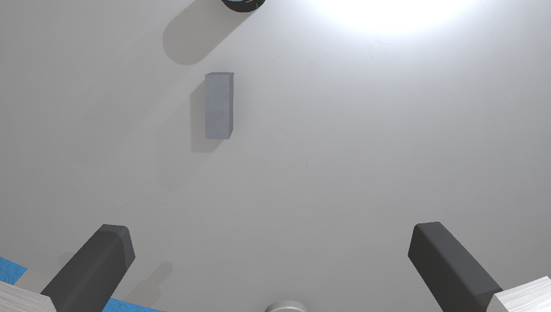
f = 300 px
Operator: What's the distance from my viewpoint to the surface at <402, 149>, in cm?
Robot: around 44.7 cm
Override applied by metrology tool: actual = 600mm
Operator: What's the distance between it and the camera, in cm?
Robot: 60 cm
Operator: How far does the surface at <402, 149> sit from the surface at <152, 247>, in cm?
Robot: around 61.6 cm
